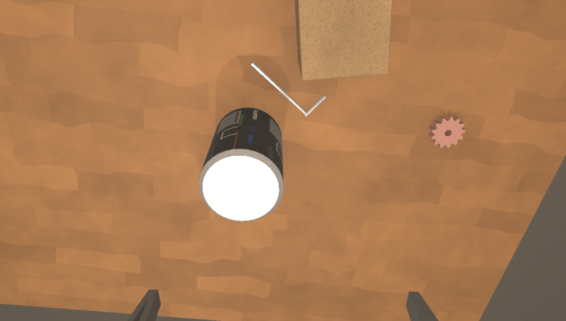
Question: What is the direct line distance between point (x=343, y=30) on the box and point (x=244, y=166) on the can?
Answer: 13.7 centimetres

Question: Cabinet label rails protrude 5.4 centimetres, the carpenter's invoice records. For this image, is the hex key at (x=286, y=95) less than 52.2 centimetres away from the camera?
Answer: yes

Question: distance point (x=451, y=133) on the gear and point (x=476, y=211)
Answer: 12.6 centimetres

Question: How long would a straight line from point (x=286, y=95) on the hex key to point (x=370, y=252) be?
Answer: 24.5 centimetres

